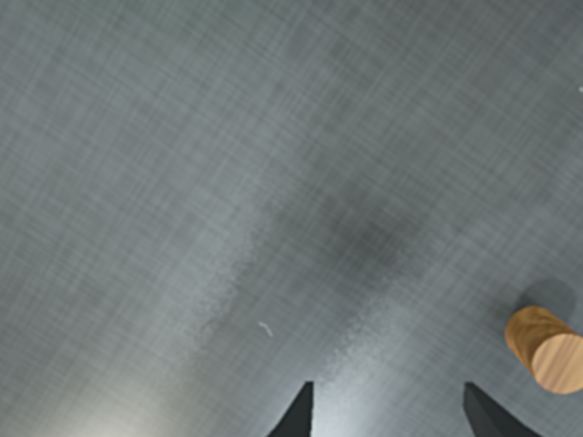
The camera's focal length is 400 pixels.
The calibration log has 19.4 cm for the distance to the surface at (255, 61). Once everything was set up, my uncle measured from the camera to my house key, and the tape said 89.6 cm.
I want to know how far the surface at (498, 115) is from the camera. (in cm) 18.1 cm.
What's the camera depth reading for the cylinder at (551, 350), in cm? 16.5 cm.
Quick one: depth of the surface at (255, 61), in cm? 19.4 cm.
